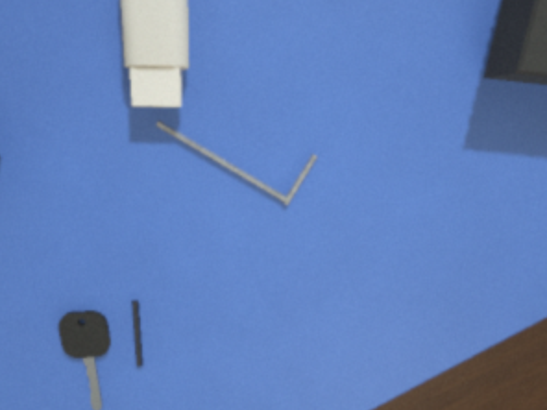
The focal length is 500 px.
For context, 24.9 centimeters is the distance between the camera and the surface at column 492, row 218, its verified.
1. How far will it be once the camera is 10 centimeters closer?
14.9 centimeters
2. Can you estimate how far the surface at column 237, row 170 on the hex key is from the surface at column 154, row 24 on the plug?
6.7 centimeters
